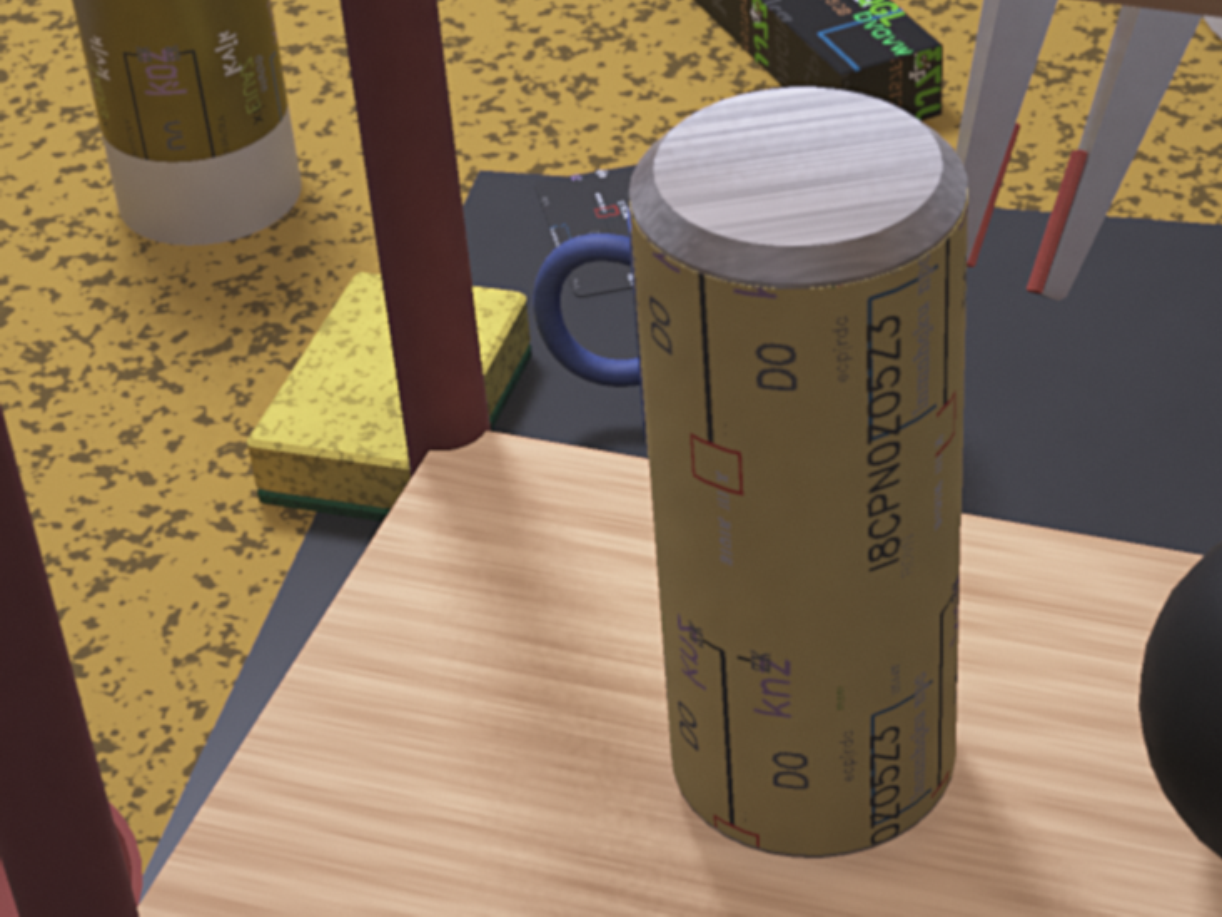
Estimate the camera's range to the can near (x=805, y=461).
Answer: 40.3 cm
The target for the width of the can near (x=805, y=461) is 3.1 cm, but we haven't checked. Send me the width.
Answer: 5.1 cm
